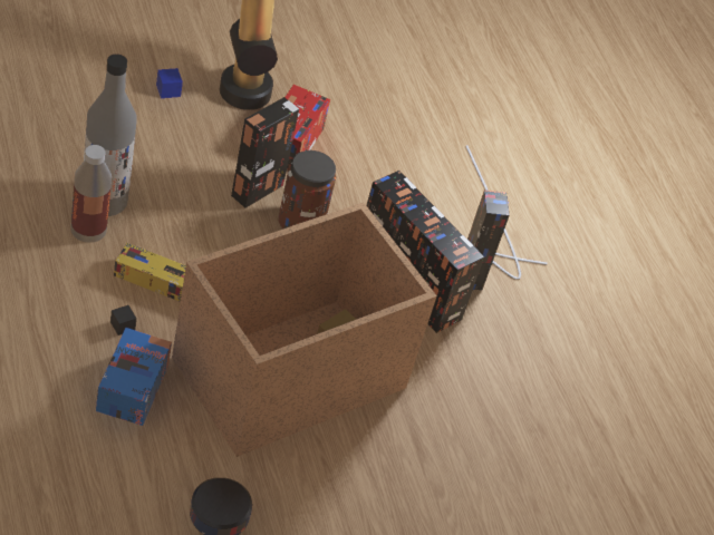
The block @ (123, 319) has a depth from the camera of 2.5 m.
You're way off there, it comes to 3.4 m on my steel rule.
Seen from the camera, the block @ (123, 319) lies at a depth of 3.4 m.
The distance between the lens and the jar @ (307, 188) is 3.6 m.
